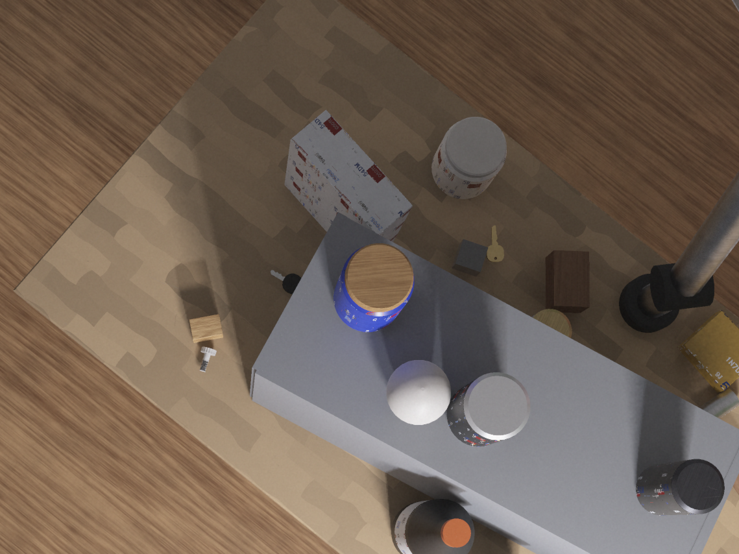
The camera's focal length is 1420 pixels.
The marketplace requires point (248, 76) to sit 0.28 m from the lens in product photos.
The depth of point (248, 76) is 1.88 m.
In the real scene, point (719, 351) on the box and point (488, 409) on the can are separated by 0.58 m, point to point.
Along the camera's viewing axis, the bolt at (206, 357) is 1.8 m out.
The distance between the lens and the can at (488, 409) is 1.38 m.
